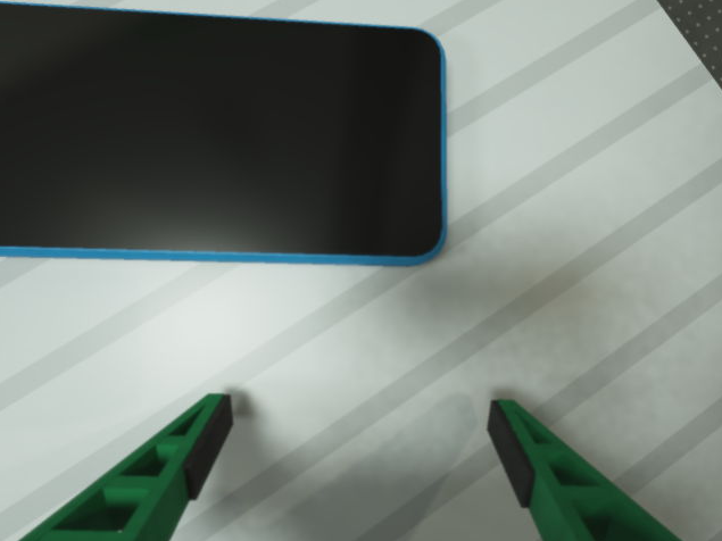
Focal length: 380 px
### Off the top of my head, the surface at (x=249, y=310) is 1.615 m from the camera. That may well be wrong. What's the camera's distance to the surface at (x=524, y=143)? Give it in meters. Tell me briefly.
It's roughly 0.119 m from the lens.

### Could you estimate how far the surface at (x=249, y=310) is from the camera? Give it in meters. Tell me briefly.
Roughly 0.108 m from the viewpoint.

